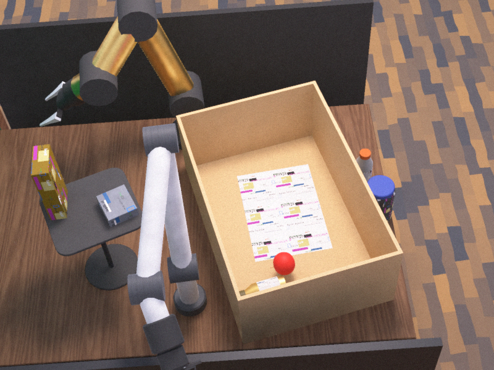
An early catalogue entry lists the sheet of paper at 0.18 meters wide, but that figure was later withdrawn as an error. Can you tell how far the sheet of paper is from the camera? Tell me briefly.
Somewhere near 2.13 meters.
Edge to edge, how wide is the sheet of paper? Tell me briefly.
Just about 0.21 meters.
